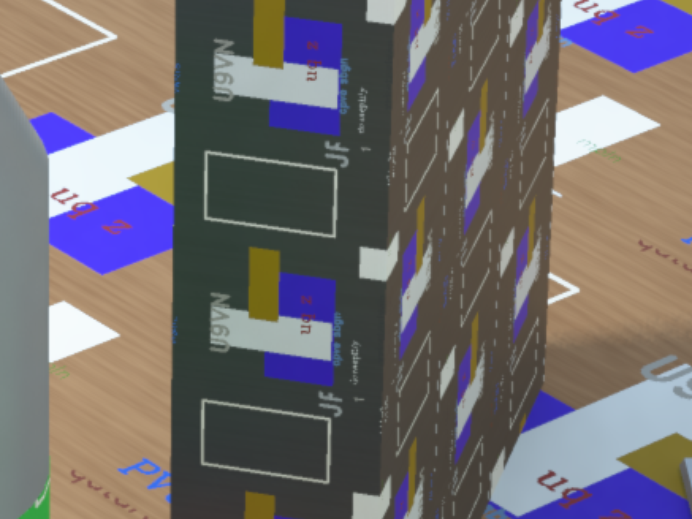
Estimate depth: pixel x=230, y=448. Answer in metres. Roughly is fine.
1.4
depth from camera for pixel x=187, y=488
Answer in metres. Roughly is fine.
1.4
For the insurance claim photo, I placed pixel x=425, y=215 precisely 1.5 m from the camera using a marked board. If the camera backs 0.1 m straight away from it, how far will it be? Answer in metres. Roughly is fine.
1.6
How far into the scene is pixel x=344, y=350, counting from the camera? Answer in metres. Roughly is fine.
1.5
